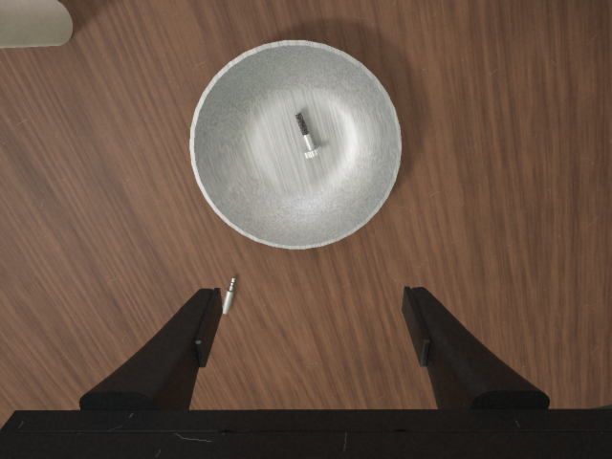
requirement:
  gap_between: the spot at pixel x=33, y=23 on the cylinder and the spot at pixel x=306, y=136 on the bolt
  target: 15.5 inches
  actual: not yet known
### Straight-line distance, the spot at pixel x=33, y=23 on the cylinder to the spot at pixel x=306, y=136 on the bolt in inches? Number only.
7.4

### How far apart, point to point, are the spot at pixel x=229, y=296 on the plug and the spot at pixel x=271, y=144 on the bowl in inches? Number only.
5.9

